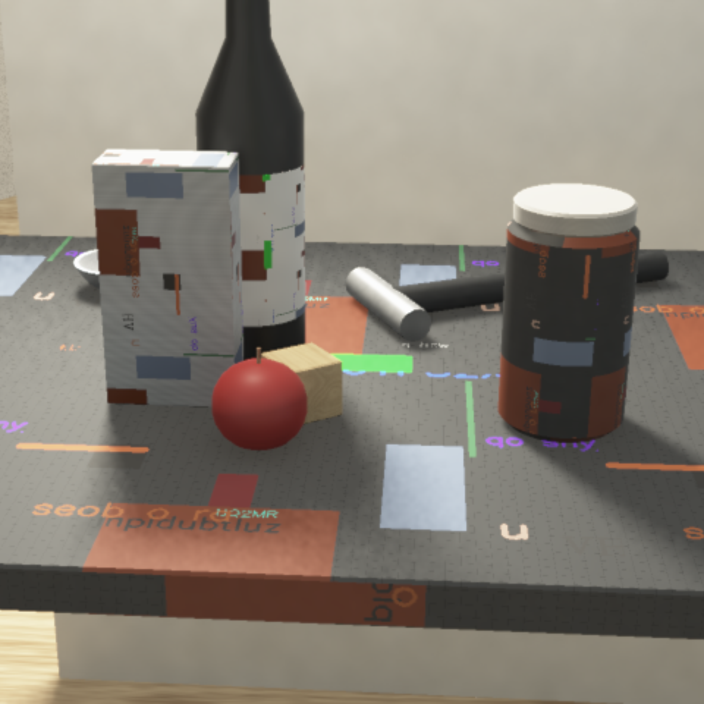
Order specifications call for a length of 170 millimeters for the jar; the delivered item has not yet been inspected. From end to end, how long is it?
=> 166 millimeters
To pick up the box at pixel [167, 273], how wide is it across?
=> 94 millimeters
